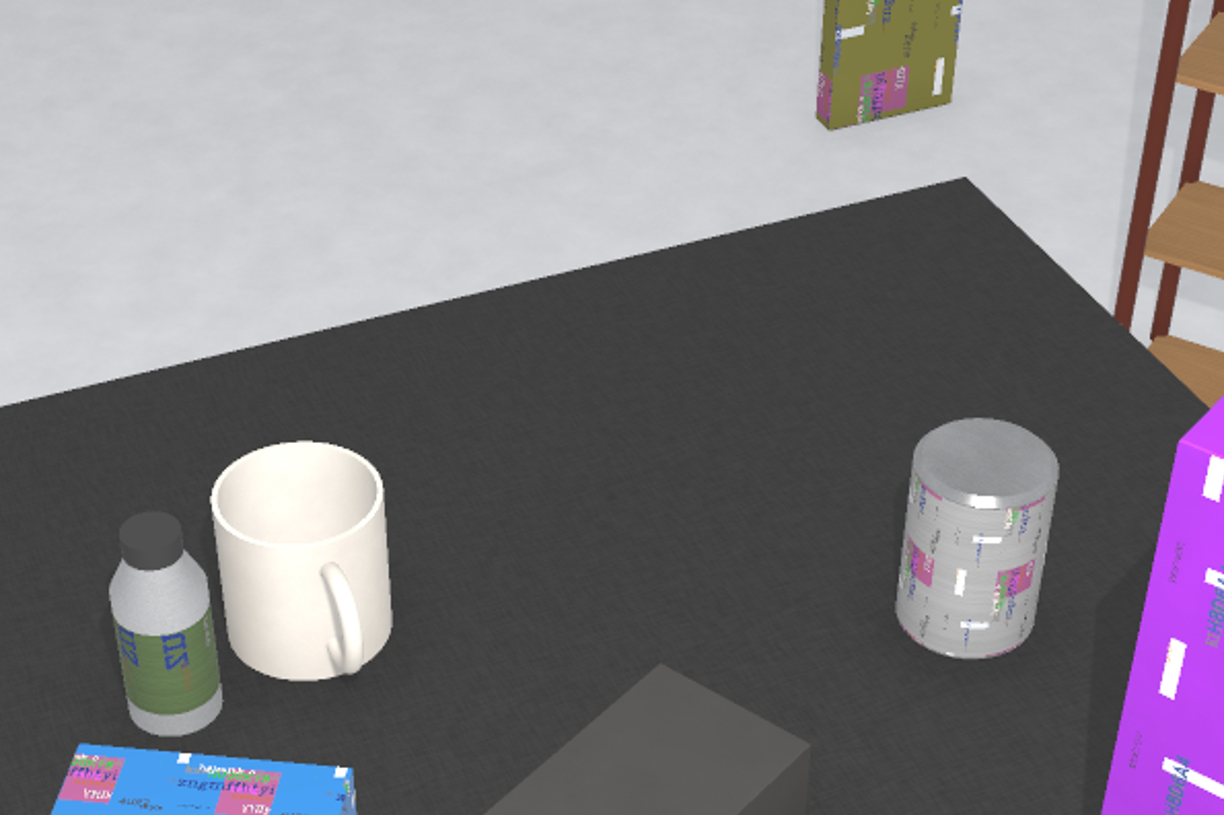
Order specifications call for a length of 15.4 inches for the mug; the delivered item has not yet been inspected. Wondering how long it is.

roughly 5 inches

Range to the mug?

roughly 48.1 inches

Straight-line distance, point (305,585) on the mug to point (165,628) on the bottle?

roughly 3 inches

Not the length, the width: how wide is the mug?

roughly 3.4 inches

